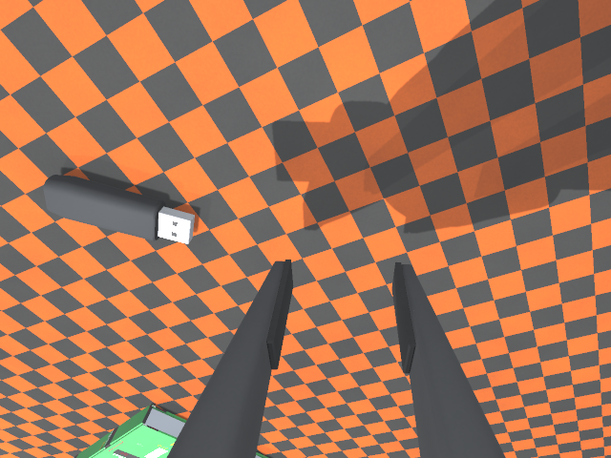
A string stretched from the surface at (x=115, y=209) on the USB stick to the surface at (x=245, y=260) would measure 0.05 m.
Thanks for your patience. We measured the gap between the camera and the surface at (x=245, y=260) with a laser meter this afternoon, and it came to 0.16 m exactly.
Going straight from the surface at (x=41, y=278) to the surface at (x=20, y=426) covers 0.17 m.
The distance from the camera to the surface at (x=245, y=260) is 0.16 m.
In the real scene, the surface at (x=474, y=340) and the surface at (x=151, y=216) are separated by 0.16 m, point to point.
